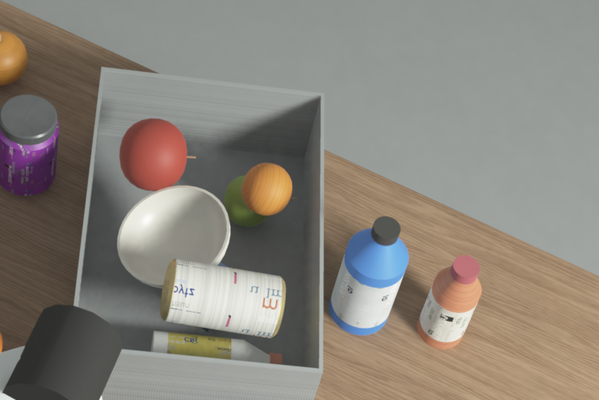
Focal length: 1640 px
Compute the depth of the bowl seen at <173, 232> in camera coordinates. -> Somewhere near 6 feet.
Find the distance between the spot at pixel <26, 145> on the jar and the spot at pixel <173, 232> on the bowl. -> Straight line: 0.6 feet.
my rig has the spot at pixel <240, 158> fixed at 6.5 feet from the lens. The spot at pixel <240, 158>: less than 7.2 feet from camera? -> yes
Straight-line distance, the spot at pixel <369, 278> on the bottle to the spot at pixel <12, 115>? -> It comes to 1.4 feet.
